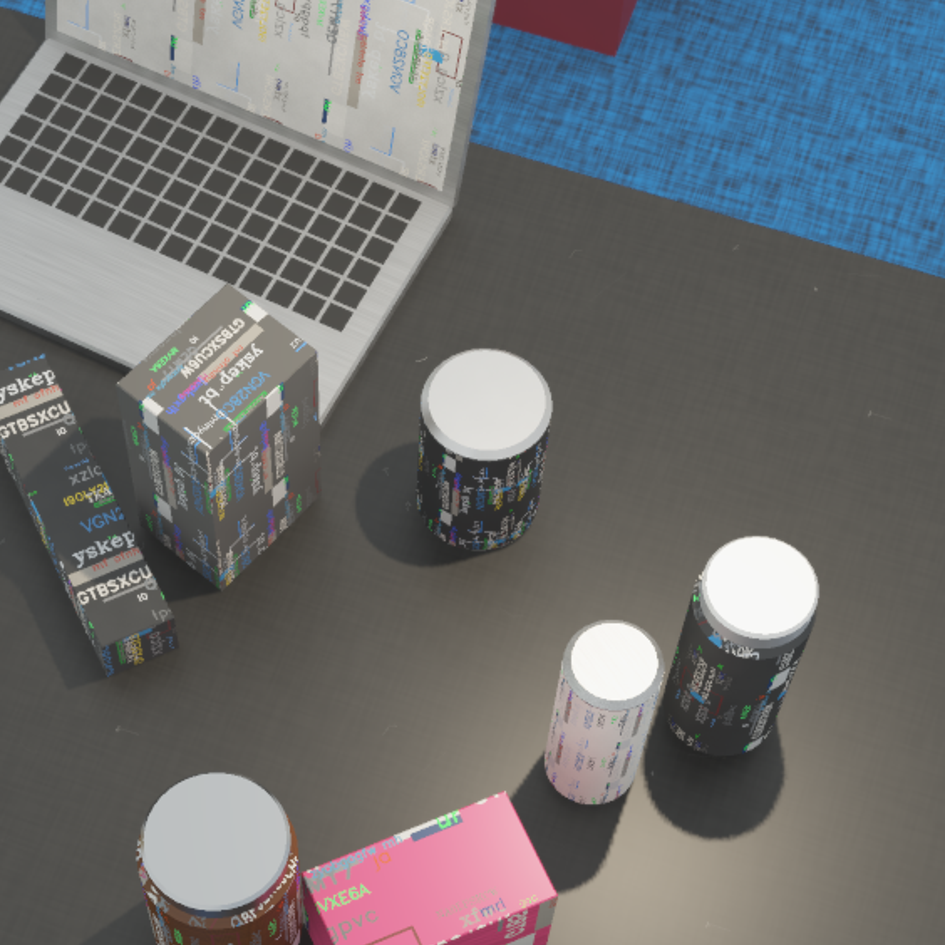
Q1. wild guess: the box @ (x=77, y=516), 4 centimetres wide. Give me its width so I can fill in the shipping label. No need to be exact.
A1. 5 centimetres

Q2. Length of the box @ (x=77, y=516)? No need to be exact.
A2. 20 centimetres

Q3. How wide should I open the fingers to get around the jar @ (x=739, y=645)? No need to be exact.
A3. 6 centimetres

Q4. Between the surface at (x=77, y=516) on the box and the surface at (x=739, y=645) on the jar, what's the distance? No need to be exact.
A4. 40 centimetres

